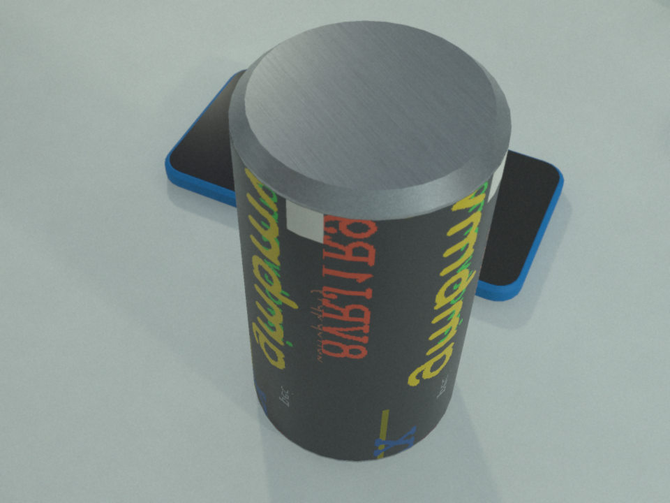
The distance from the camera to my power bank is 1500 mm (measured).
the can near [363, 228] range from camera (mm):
196
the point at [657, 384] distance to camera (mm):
305
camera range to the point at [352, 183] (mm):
194
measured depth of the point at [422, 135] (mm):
203
